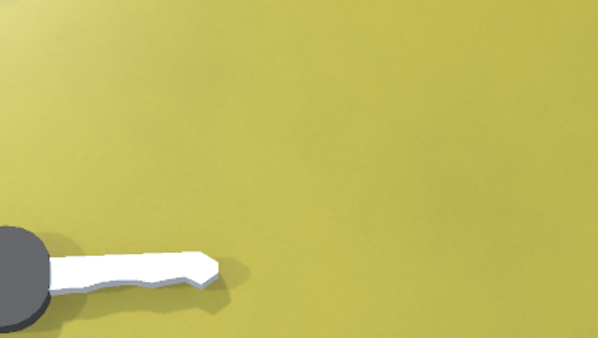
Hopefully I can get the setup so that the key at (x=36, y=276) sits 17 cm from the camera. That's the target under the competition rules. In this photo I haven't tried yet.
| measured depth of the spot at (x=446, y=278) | 19 cm. |
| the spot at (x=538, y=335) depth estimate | 18 cm. |
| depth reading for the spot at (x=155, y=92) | 20 cm. |
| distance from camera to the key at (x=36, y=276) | 18 cm. |
